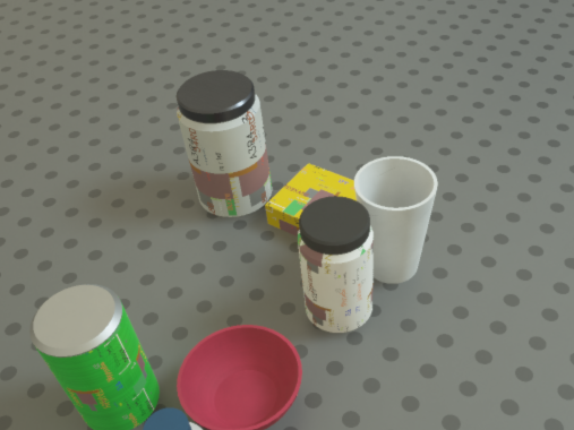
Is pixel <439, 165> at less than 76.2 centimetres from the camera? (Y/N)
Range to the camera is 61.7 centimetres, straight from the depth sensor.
Y.

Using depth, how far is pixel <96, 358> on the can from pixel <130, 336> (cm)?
Approximately 2.9 centimetres.

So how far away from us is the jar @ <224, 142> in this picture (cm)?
Approximately 52.6 centimetres.

